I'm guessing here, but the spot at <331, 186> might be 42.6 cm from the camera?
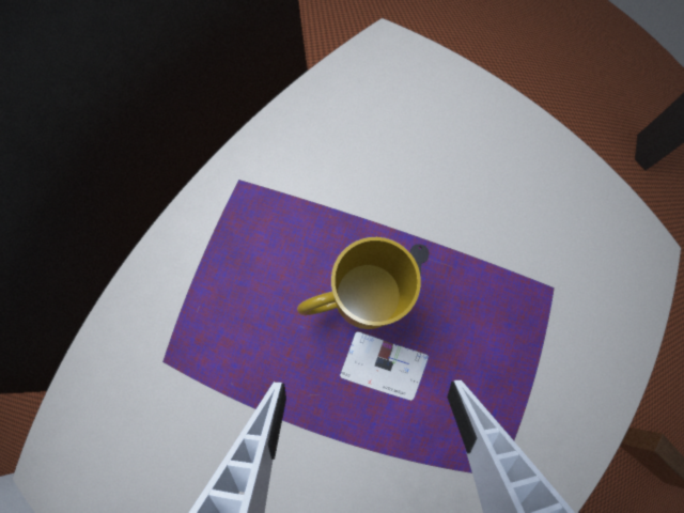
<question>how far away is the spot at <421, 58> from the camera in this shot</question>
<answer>Around 45.4 cm</answer>
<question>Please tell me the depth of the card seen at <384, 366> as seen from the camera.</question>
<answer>Around 32.9 cm</answer>
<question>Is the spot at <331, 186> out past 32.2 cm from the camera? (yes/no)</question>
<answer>Yes</answer>
